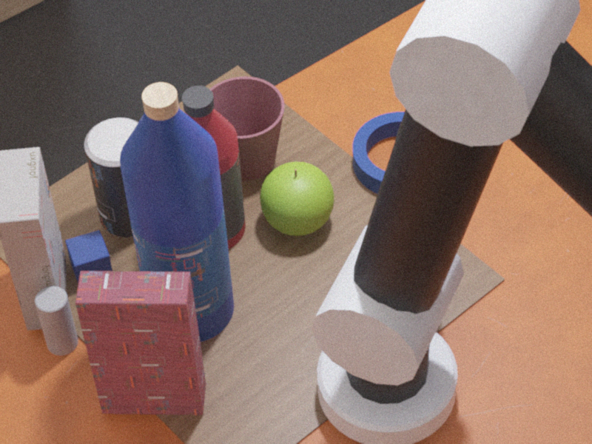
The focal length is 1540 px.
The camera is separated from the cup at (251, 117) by 168.5 centimetres.
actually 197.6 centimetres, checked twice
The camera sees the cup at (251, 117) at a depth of 197.6 centimetres.
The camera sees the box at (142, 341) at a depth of 163 centimetres.
